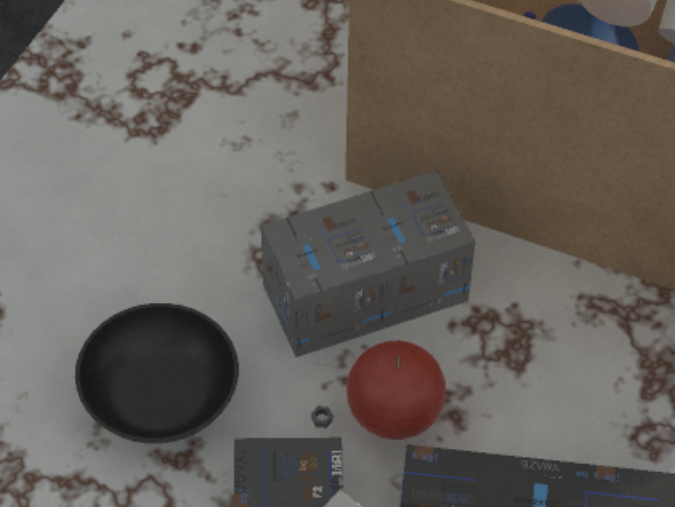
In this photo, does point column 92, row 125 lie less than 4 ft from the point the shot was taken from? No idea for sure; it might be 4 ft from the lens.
No.
